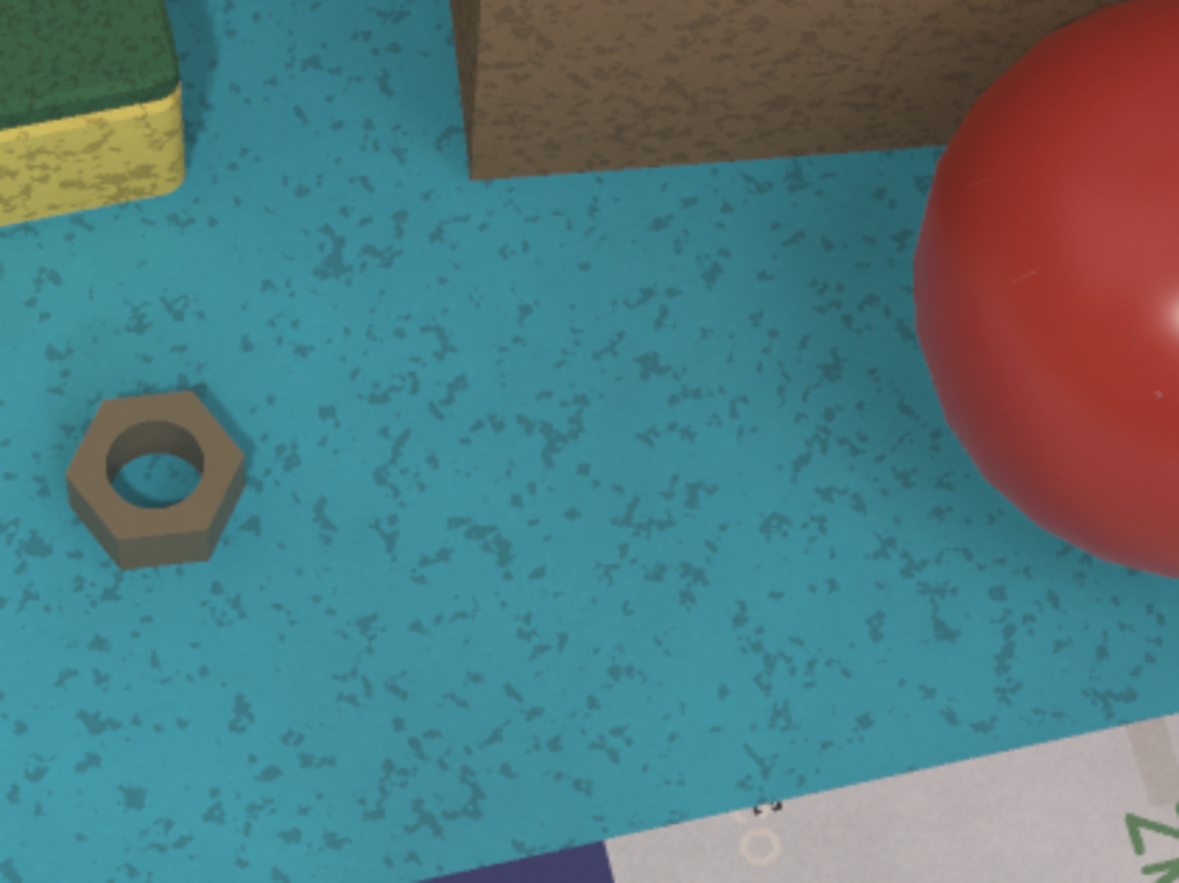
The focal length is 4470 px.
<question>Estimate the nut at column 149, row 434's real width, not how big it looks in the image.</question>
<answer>0.022 m</answer>
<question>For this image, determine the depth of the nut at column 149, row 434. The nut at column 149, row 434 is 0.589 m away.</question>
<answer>0.589 m</answer>
